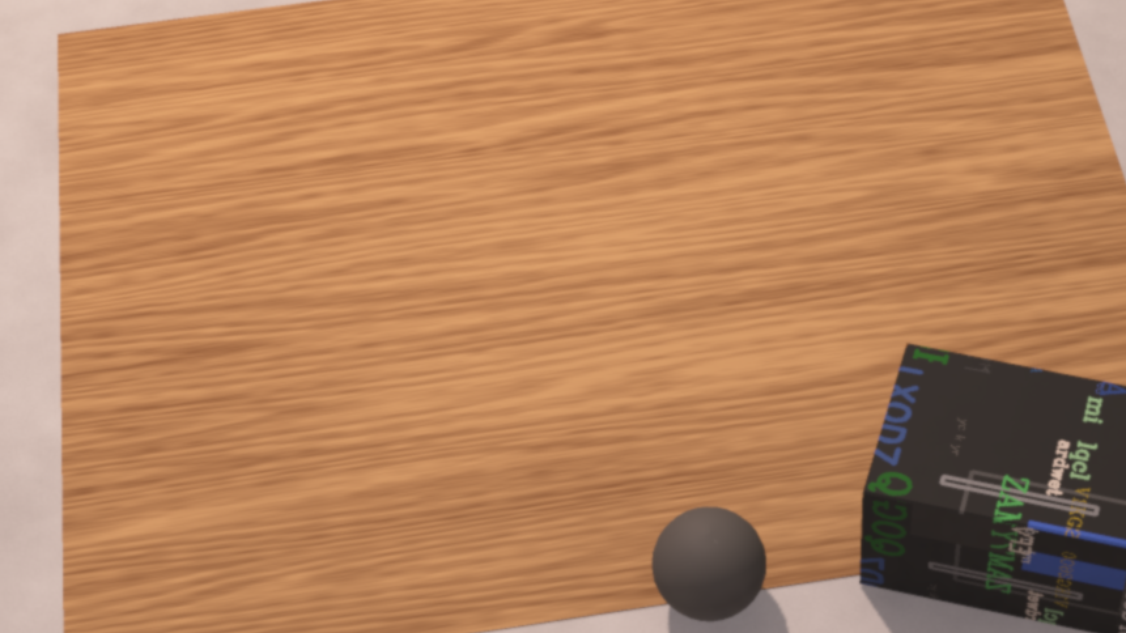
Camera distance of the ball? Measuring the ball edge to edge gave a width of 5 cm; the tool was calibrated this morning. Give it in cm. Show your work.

Physical size = 5.0 cm (given)
Edges: (651, 563), (765, 563)
Size in the image = 765 - 651 = 114 px
Focal length ≈ 2380 px
Depth = focal length * physical size / size in the image = 2380 * 5.0 / 114 = 104.4 cm
